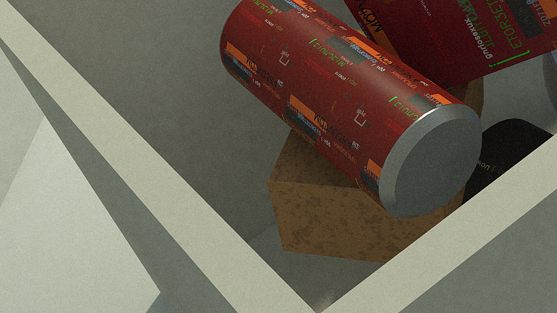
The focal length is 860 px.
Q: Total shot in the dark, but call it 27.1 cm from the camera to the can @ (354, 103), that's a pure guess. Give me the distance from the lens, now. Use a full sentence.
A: The distance between the lens and the can @ (354, 103) is 34.2 cm.
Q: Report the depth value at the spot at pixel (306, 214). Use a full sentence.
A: Measured from the camera, the spot at pixel (306, 214) is 39.7 cm away.
